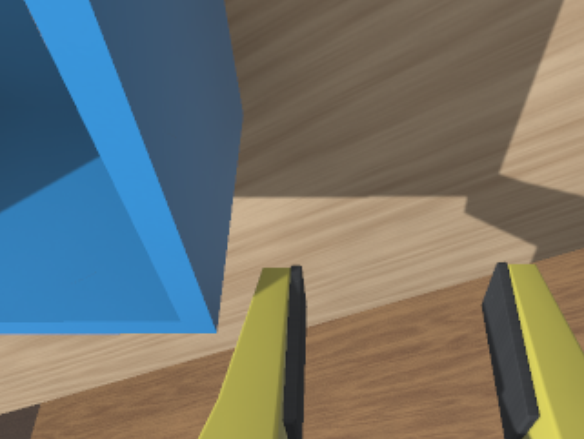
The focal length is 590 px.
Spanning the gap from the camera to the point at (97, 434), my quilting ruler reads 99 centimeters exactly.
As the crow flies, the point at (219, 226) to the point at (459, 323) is 60 centimeters.
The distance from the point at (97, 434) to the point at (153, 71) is 101 centimeters.
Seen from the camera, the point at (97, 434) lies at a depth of 99 centimeters.
